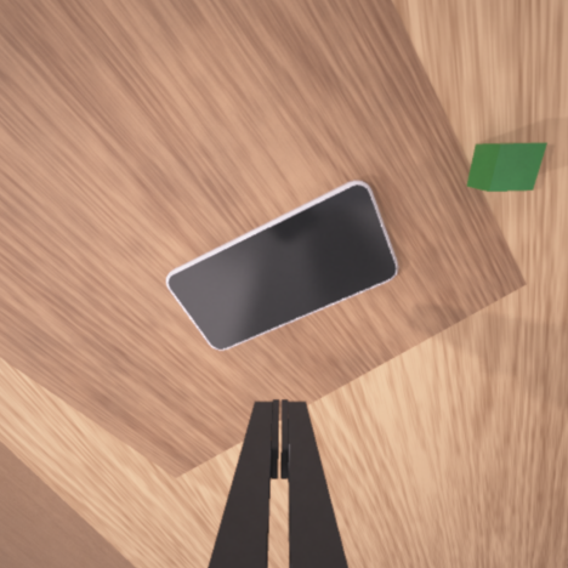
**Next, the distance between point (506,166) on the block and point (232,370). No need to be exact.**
Roughly 24 cm.

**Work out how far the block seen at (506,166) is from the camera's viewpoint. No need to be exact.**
Roughly 17 cm.

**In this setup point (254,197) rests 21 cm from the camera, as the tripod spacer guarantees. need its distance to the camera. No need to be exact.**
Depth: 21 cm.

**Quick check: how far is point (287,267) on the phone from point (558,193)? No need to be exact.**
It comes to 19 cm.

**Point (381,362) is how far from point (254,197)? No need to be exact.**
Straight line: 18 cm.

